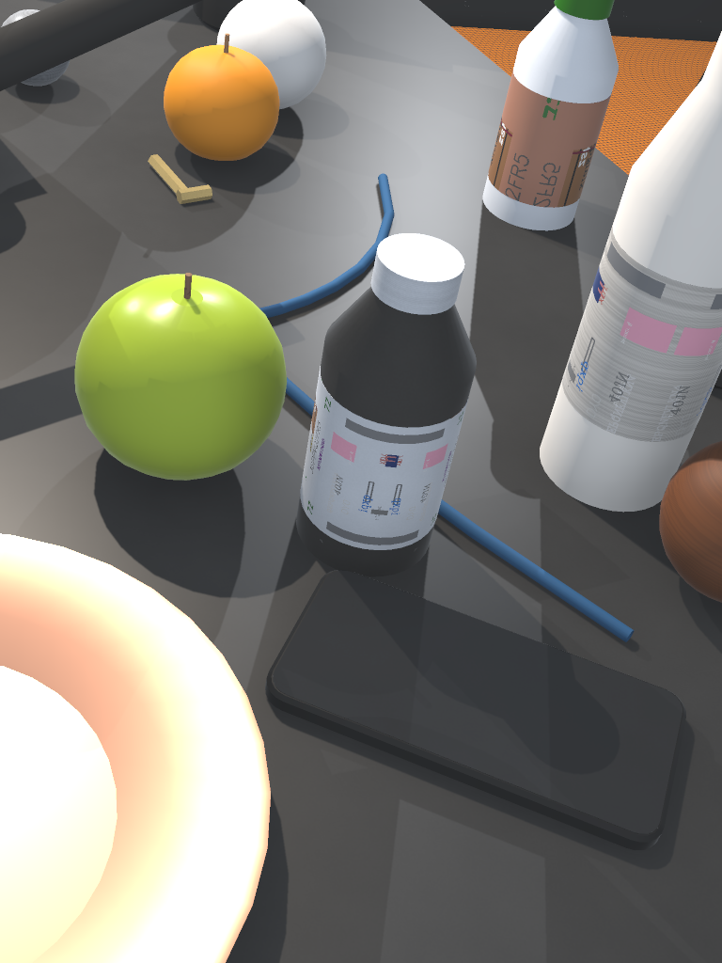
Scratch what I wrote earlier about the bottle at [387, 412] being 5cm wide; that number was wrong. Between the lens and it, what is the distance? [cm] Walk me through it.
Actual span ~ 5.4 cm
Opposite edges: (317, 386), (462, 422)
Apparent span = sqrt((462 - 317)**2 + (422 - 386)**2) = 149 px
Focal length ~ 1220 px
Distance from the camera = focal length * actual span / apparent span = 1220 * 5.4 / 149 = 44.2 cm
